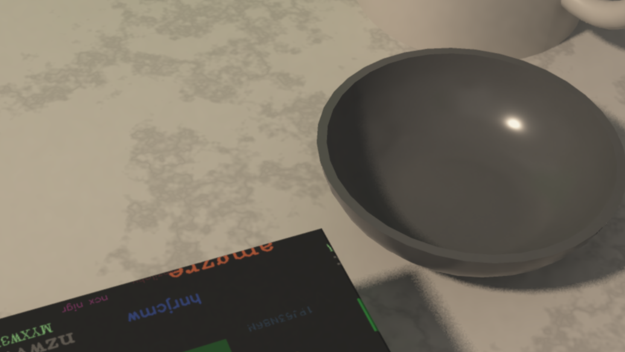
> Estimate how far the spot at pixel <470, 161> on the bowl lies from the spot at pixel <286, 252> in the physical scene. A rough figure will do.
approx. 4 inches
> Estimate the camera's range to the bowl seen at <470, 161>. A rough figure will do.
approx. 14 inches
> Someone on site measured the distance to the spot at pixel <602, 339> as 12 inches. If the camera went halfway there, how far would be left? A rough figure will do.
6 inches
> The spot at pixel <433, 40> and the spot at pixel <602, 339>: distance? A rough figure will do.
approx. 5 inches
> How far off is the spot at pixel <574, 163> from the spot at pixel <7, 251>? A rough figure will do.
approx. 7 inches
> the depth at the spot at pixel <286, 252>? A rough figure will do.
approx. 11 inches
